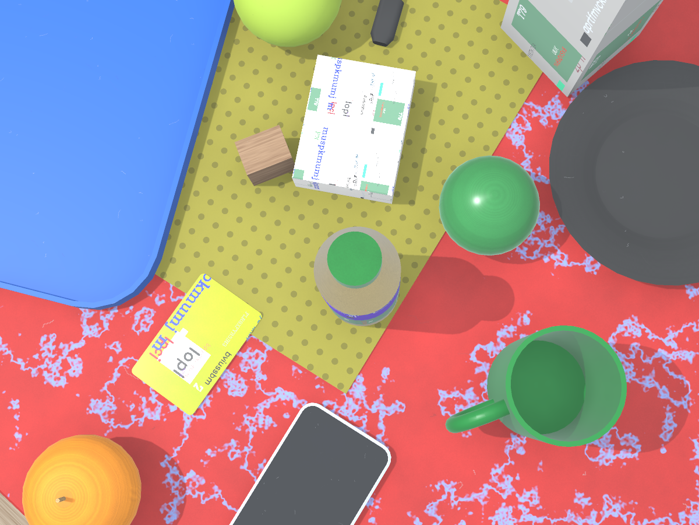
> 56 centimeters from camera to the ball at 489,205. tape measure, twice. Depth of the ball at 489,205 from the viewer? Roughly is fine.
56 centimeters from the camera.
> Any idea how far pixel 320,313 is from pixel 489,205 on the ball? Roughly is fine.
15 centimeters
